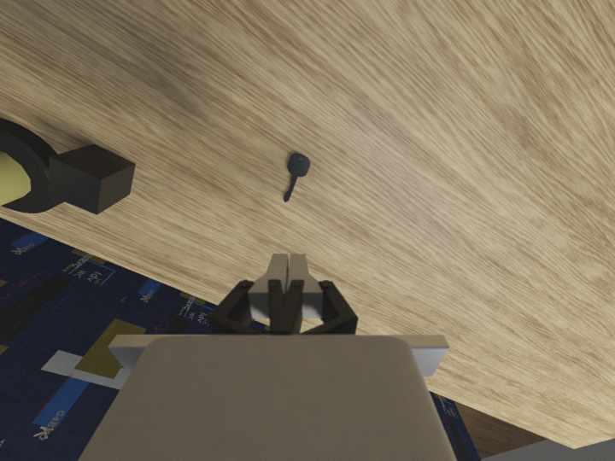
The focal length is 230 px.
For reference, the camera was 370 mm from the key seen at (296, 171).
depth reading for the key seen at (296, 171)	370 mm
